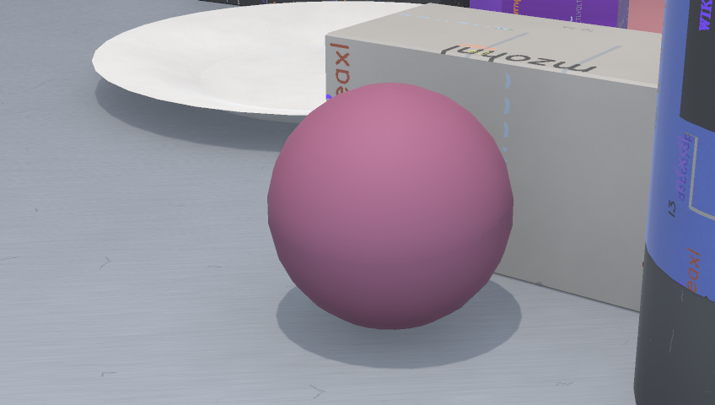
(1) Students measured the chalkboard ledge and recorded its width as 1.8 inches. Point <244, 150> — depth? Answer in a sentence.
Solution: The distance between the lens and point <244, 150> is 19 inches.
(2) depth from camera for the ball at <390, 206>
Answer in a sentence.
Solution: Measured from the camera, the ball at <390, 206> is 12 inches away.
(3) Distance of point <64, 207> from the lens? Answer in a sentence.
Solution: The distance from the camera to point <64, 207> is 17 inches.
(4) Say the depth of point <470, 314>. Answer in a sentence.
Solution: The distance from the camera to point <470, 314> is 14 inches.
